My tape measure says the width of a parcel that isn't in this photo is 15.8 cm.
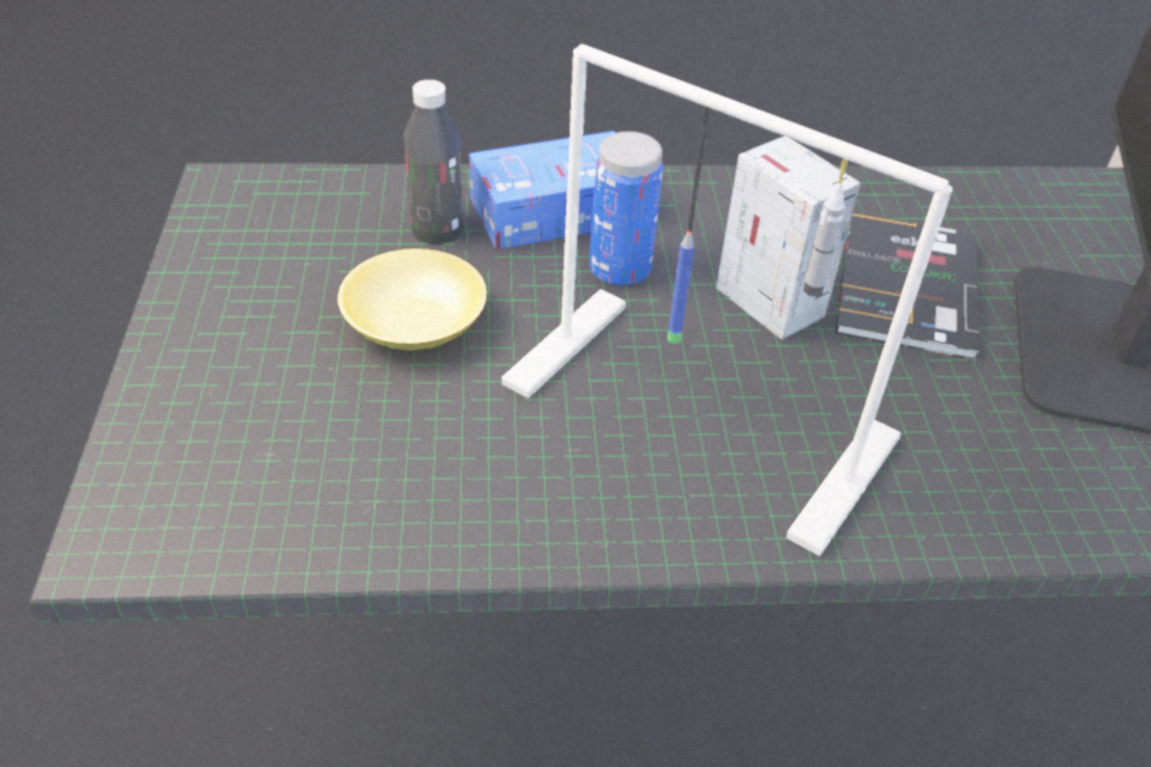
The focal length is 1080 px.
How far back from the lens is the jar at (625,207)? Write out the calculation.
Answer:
Real span ≈ 6.3 cm
Edges: (593, 205), (658, 211)
Span in the image = √((658 - 593)² + (211 - 205)²) = 65 px
Distance = focal length × real span / span in the image = 1080 × 6.3 / 65 = 104.7 cm
